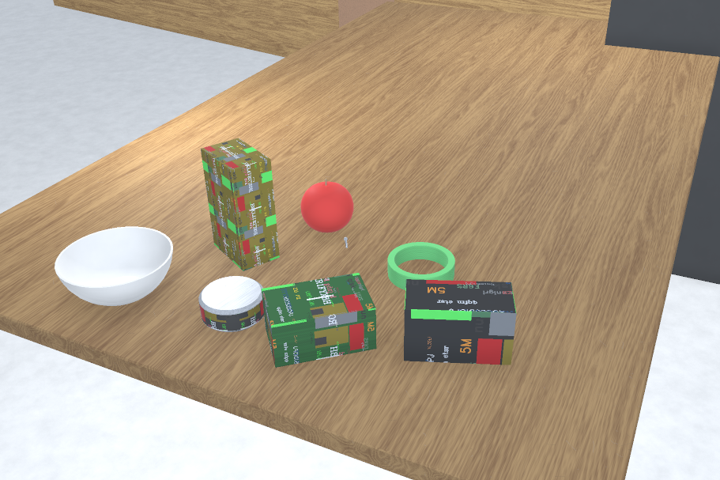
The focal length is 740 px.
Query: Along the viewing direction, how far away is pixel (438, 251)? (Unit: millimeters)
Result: 1065
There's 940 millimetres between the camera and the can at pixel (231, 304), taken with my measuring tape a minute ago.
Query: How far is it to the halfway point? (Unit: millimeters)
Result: 470
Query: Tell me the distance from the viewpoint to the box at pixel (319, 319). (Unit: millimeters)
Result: 866
